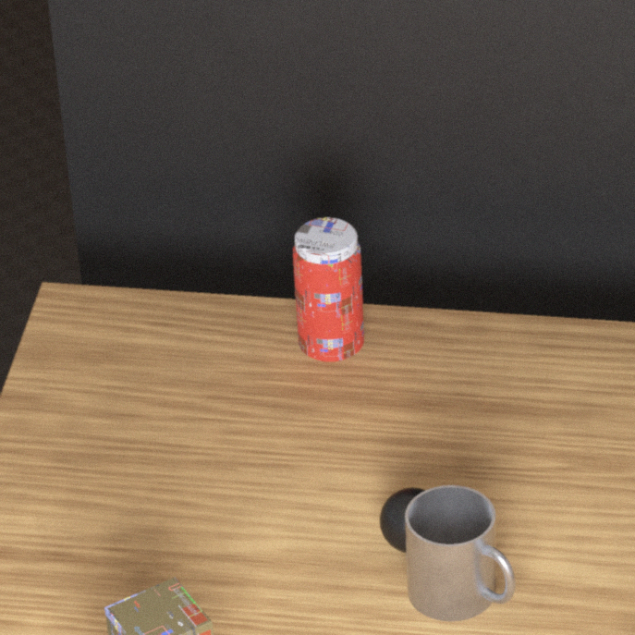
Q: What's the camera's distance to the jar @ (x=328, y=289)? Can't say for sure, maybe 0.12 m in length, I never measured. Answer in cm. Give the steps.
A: Real size ≈ 16.0 cm
Edge pixels: (324, 218), (333, 362)
Size in pixels = √((333 - 324)² + (362 - 218)²) = 144 px
Focal length ≈ 2990 px
Distance from the camera = focal length · real size / size in pixels = 2990 · 16.0 / 144 = 332.2 cm
